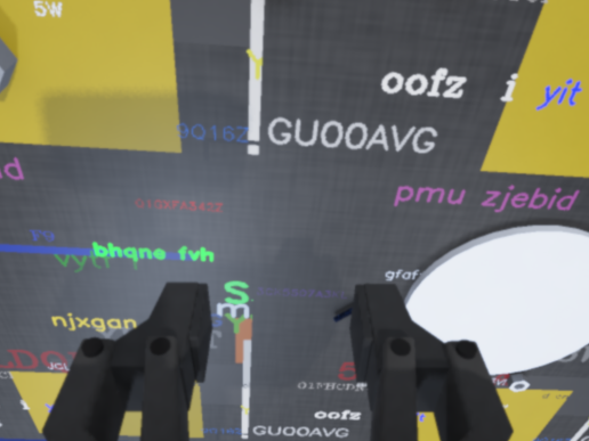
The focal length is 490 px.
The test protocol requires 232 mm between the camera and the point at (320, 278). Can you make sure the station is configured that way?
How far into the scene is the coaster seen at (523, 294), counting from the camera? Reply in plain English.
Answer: I'd say 228 mm.
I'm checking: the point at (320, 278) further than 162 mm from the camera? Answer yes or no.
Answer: yes
